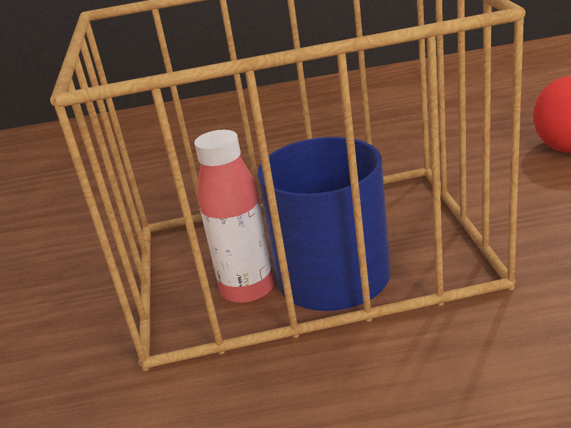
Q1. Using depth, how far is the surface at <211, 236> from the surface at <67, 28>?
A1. 64 cm

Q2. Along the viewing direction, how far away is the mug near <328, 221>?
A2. 47 cm

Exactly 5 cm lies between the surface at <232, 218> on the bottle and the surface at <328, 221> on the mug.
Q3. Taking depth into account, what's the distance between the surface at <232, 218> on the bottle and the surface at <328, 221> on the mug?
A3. 5 cm

